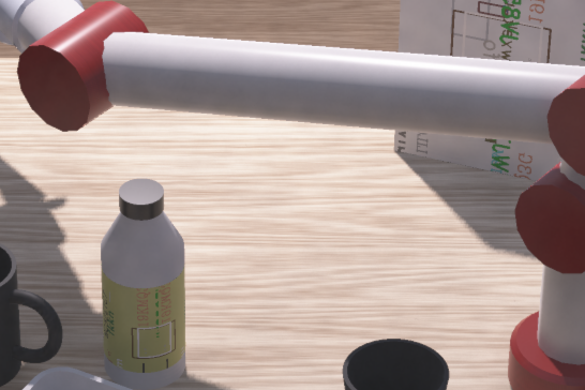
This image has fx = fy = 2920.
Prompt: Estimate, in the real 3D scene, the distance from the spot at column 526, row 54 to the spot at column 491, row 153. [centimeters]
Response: 10 centimetres

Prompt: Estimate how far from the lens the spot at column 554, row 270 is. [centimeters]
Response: 194 centimetres

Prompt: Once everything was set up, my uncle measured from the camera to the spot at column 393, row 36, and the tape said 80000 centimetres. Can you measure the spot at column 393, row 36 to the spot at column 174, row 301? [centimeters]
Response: 166 centimetres

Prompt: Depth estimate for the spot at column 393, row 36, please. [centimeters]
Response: It looks closer to 359 centimetres, so I'd double-check that 80000 centimetres.

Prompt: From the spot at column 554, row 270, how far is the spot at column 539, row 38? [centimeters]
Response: 25 centimetres

